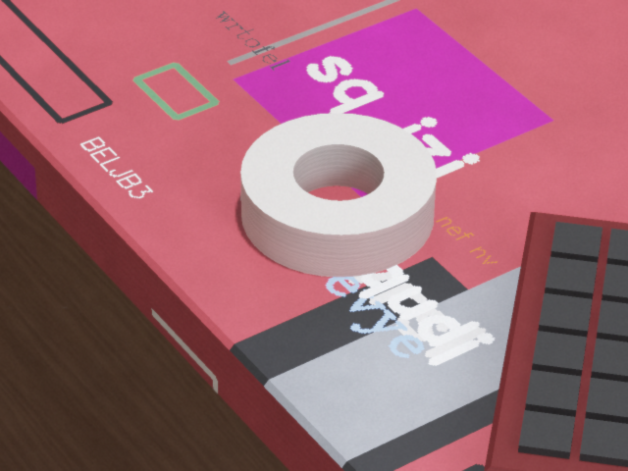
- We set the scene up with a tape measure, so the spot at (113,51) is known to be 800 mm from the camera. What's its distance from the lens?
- 800 mm
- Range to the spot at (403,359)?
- Around 691 mm
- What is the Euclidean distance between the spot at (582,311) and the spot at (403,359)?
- Around 50 mm
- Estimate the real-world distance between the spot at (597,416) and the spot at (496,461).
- Around 31 mm
